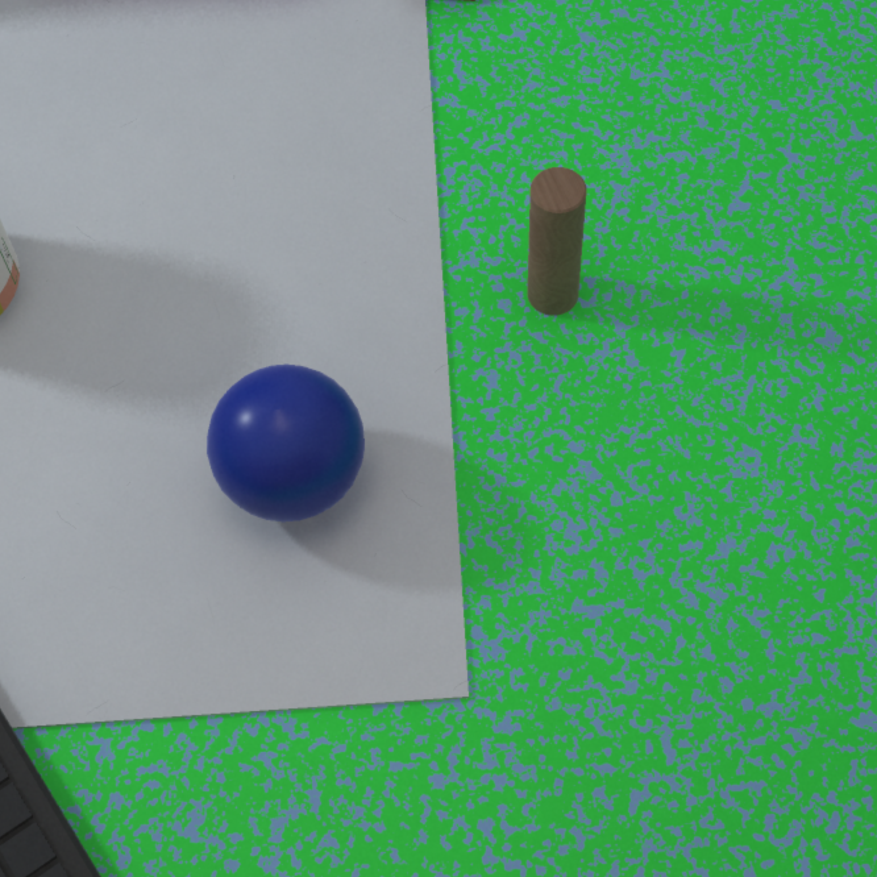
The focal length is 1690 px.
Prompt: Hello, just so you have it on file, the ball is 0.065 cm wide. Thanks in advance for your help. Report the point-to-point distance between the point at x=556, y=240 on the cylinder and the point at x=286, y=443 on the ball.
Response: about 0.149 m

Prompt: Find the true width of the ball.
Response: Roughly 0.065 m. The 0.065 cm figure must have the wrong number or unit.

